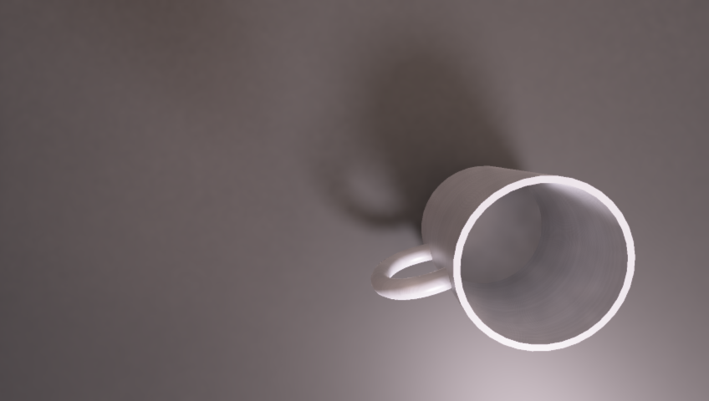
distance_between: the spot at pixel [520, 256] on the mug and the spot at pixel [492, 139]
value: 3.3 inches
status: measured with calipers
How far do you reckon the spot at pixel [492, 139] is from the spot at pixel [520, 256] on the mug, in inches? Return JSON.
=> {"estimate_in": 3.3}
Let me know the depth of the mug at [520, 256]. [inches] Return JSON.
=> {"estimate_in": 11.1}
